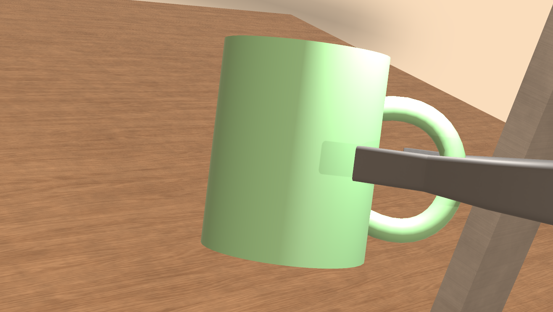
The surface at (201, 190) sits 274cm from the camera.
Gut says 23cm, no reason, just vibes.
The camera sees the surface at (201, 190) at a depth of 274cm.
